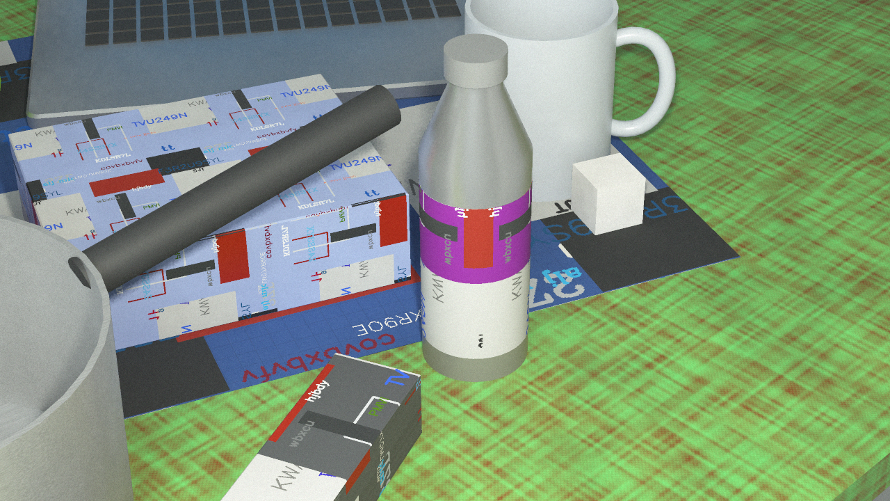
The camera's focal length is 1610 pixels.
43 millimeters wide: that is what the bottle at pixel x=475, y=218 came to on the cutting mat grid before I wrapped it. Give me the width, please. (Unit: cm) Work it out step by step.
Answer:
Real span = 4.3 cm (given)
There's nothing to calculate: the width is 4.3 cm.
